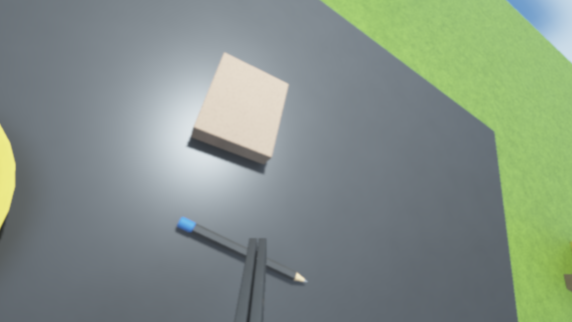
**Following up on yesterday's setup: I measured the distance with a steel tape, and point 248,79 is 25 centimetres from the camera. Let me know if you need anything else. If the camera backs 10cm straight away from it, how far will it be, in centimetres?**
35cm.

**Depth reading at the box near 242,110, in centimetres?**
Approx. 23.4cm.

